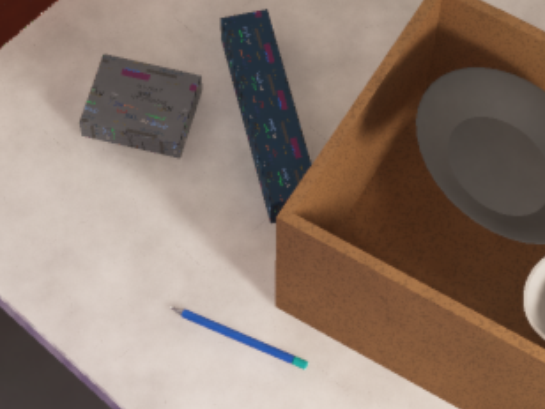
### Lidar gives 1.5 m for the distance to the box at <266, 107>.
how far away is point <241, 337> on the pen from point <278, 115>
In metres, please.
0.2 metres

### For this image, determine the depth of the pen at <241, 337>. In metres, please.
1.43 metres

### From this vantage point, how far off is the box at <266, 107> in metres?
1.5 metres

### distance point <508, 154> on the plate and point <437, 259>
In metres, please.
0.14 metres

